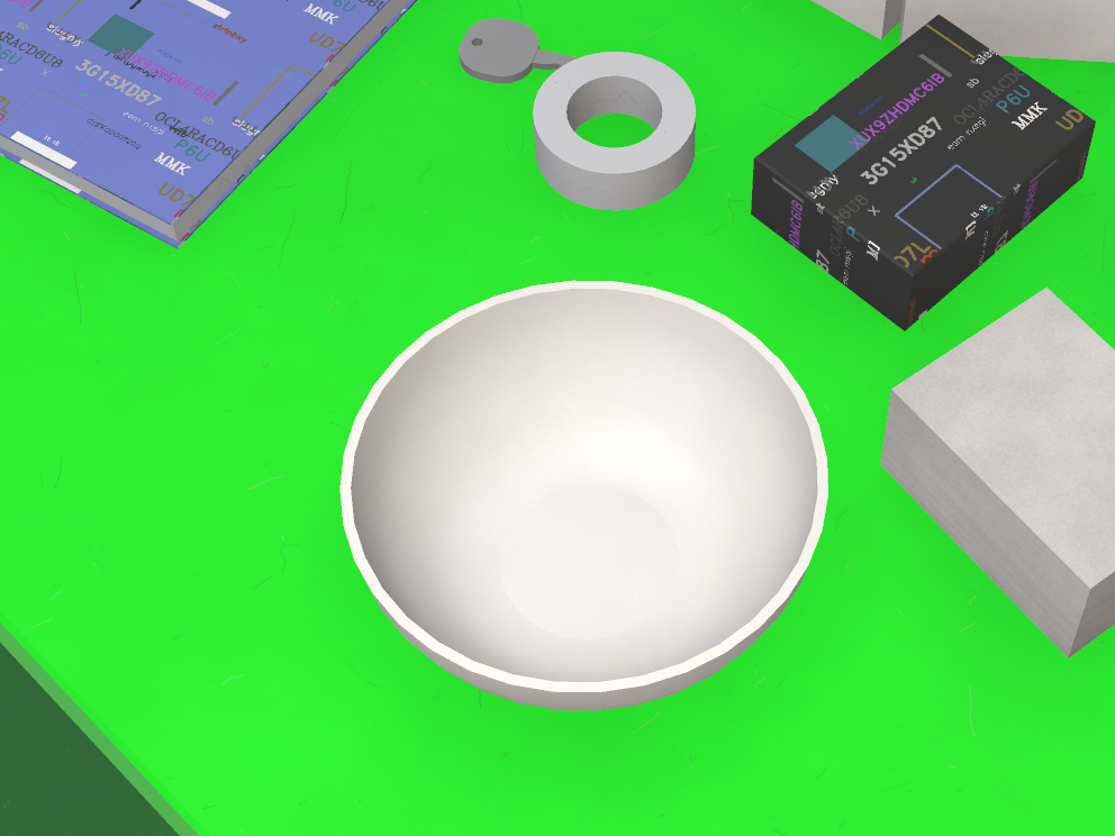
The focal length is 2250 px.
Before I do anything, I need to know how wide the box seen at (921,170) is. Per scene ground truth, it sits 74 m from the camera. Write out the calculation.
74 m can't be right, so I'll go by the picture.
Distance from the camera ≈ 74.1 cm
Edges: (811, 259), (1026, 74)
Span in the image = √((1026 - 811)² + (259 - 74)²) = 284 px
Physical span = distance from the camera × span in the image / focal length = 74.1 × 284 / 2250 = 9.4 cm
